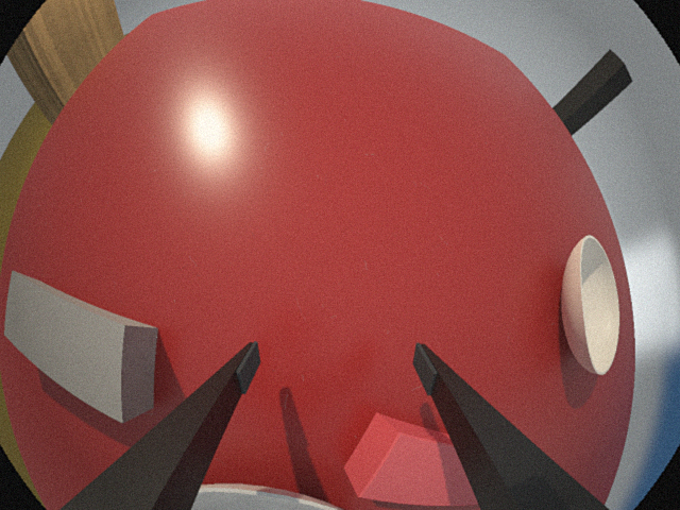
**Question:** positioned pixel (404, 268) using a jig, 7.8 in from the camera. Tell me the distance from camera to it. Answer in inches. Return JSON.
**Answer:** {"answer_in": 7.8}

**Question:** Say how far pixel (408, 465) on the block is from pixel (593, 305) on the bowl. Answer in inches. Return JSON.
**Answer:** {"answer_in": 15.8}

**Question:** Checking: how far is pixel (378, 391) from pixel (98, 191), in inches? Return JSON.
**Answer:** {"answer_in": 13.2}

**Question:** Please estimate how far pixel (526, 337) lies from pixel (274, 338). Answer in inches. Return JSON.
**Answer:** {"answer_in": 10.3}

